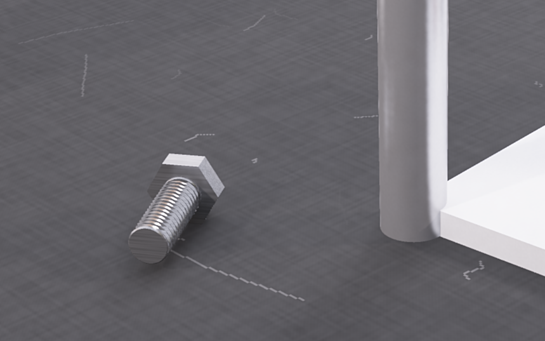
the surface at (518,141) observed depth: 0.527 m
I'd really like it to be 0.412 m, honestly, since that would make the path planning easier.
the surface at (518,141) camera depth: 0.527 m
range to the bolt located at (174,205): 0.485 m
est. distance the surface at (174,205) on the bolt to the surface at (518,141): 0.112 m
